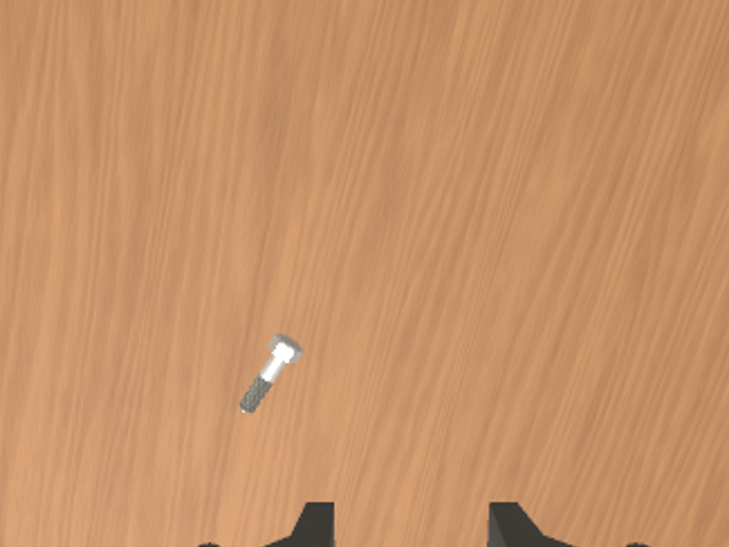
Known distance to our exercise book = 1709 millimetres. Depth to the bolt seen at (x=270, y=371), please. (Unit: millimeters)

205 millimetres.

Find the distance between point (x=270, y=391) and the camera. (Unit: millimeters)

214 millimetres.

